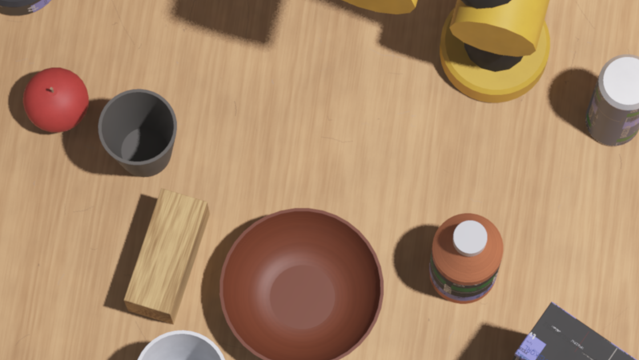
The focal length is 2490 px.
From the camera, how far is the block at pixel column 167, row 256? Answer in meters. 2.3
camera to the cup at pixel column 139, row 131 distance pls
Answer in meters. 2.4
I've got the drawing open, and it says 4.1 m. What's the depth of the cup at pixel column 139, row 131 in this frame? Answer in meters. 4.1
